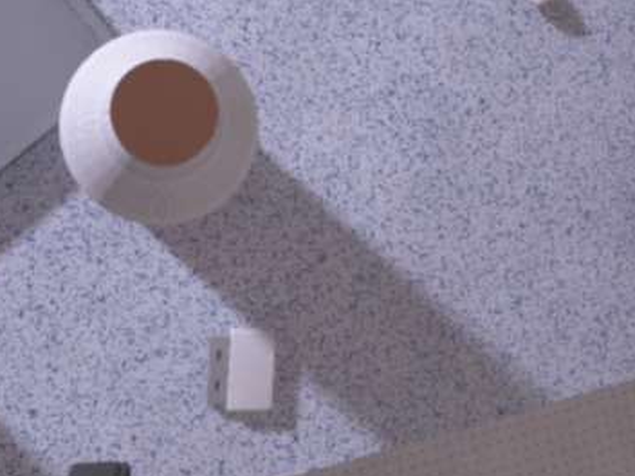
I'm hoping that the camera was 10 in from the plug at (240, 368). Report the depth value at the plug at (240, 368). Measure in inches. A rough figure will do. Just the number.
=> 15
